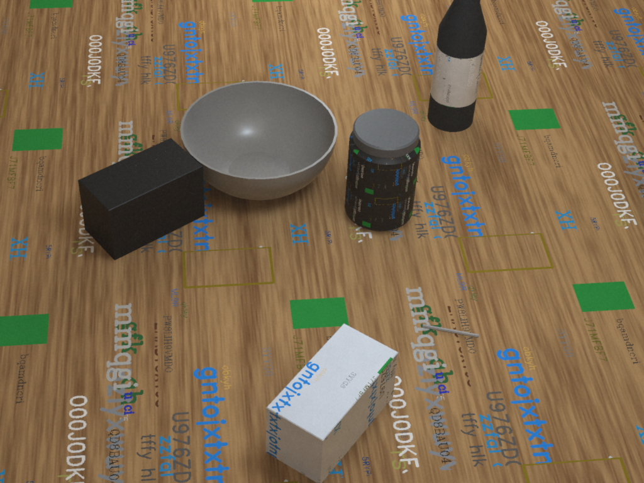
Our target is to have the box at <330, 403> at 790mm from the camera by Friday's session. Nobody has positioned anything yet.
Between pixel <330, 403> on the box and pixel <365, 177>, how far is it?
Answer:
315mm.
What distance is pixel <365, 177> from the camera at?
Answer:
1312mm.
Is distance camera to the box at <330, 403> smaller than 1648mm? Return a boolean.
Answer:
True
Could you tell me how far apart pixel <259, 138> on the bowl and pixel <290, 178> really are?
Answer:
156mm.
